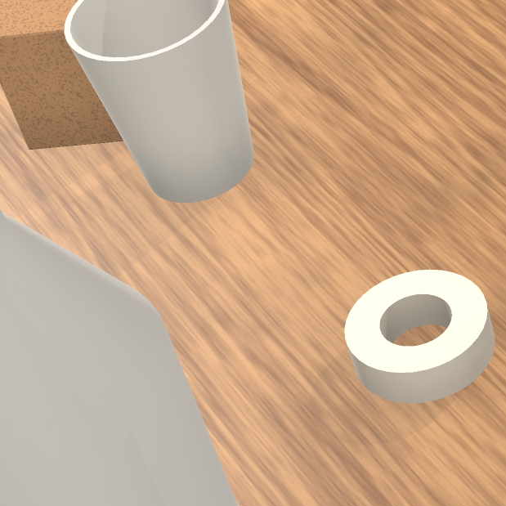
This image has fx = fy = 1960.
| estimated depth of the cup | 91 cm |
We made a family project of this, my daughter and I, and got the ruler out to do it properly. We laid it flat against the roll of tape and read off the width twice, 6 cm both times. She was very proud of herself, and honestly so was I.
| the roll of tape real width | 6 cm |
